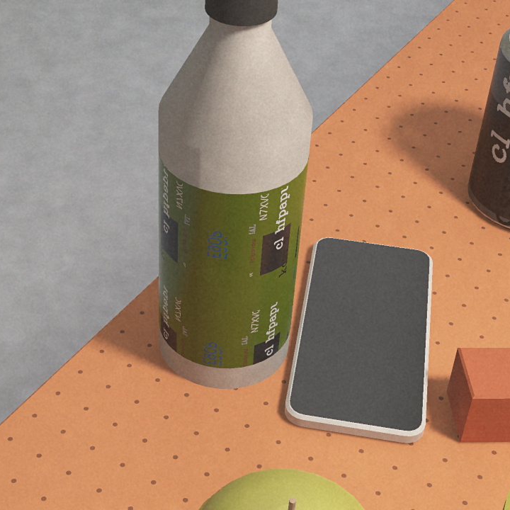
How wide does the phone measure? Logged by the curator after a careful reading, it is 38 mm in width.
38 mm

